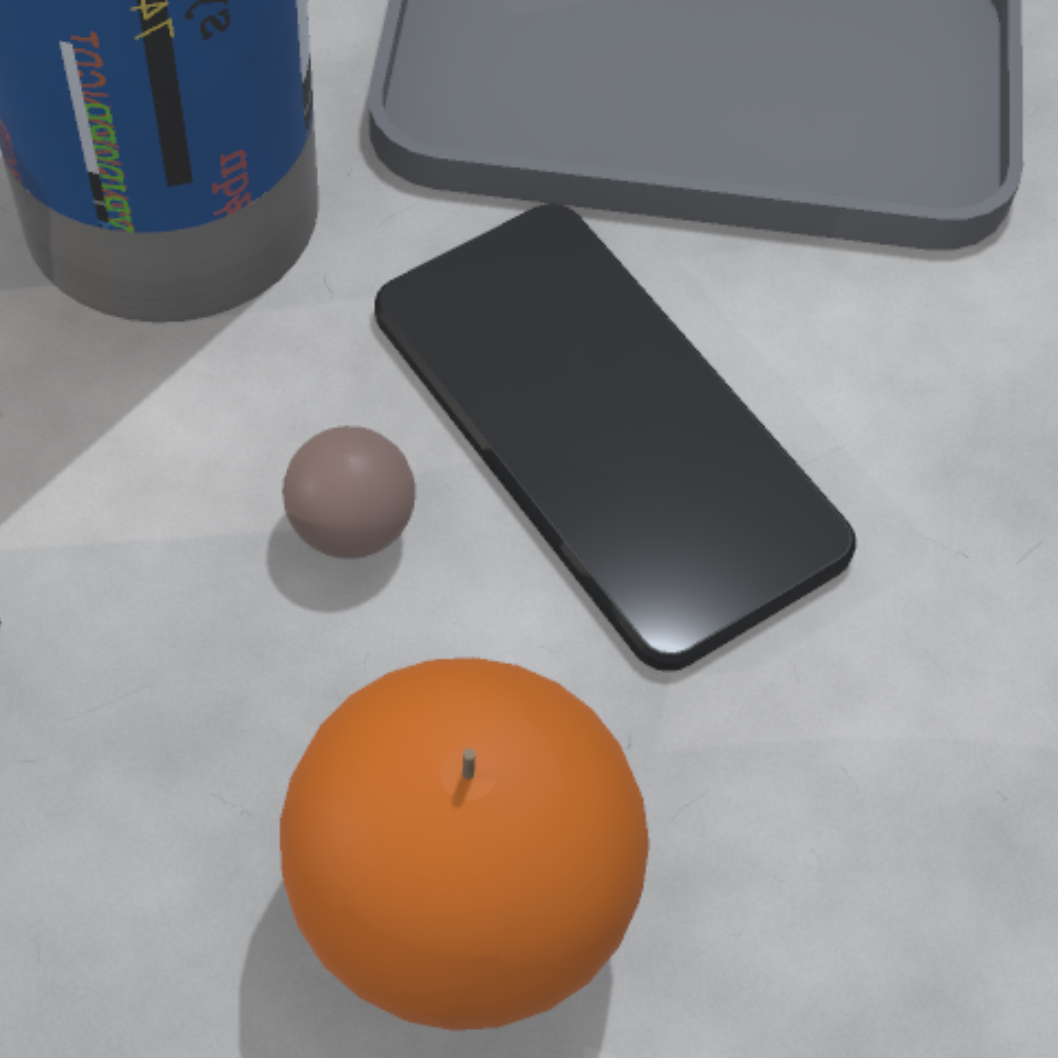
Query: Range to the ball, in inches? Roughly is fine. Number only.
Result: 19
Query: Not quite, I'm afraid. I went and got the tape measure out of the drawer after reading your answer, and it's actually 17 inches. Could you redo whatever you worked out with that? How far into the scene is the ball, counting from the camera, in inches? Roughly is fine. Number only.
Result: 17
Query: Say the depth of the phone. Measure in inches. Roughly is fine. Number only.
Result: 18
